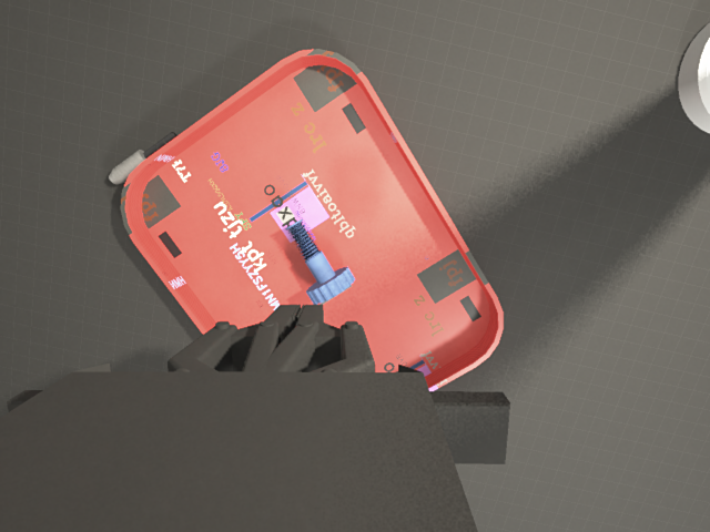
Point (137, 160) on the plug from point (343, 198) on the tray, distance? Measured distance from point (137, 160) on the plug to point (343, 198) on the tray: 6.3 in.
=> 6.3 in
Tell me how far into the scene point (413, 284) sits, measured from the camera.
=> roughly 12.3 in
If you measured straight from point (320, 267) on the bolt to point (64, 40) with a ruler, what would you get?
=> roughly 10.1 in
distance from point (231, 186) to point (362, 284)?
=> roughly 5.2 in
